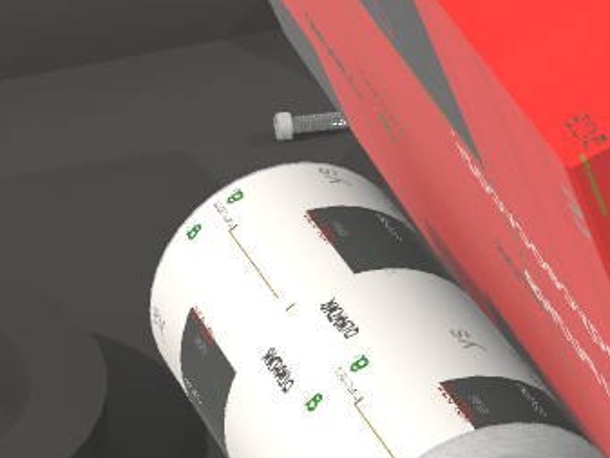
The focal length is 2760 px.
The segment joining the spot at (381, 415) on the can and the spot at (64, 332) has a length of 12 centimeters.
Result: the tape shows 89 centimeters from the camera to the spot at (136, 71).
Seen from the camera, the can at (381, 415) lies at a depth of 61 centimeters.
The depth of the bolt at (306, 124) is 85 centimeters.
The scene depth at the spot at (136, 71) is 89 centimeters.
